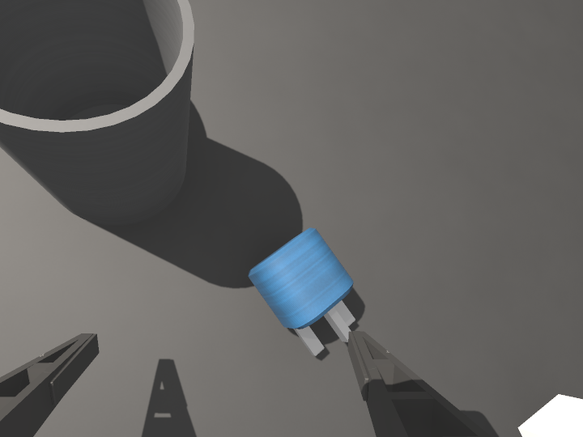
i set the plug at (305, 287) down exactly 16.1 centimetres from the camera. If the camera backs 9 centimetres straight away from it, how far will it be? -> Going by the figure you gave, it's 25.1 centimetres.
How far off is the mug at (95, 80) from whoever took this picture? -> That's 17 centimetres.
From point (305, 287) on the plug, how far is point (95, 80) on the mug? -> Straight line: 13.3 centimetres.
